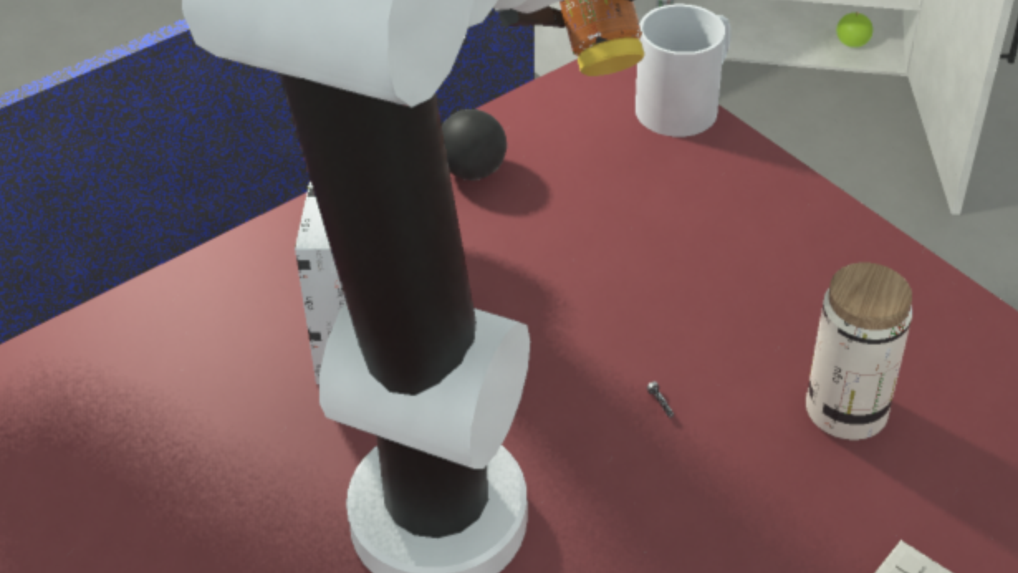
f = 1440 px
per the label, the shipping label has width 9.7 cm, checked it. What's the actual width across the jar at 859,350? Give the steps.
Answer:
Depth ~ 116.4 cm
Edge pixels: (816, 341), (901, 360)
Apparent size = sqrt((901 - 816)**2 + (360 - 341)**2) = 87 px
Physical size = depth * apparent size / focal length = 116.4 * 87 / 1440 = 7.0 cm
